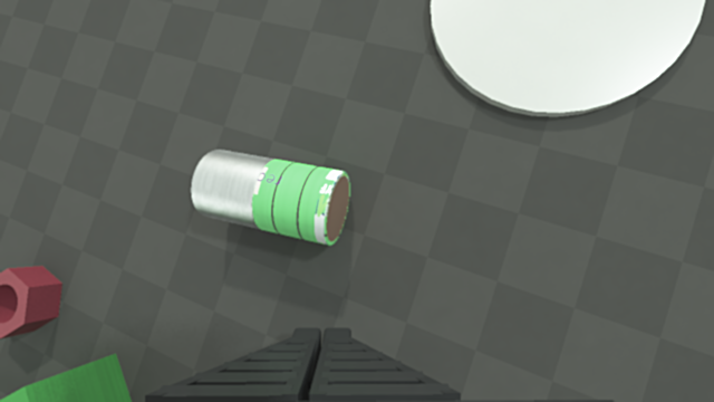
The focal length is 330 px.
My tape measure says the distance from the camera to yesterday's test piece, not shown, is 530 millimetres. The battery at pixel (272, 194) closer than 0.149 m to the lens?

Yes

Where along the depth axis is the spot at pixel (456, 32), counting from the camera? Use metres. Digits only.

0.123

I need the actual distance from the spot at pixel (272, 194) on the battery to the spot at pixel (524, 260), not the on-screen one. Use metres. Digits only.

0.087

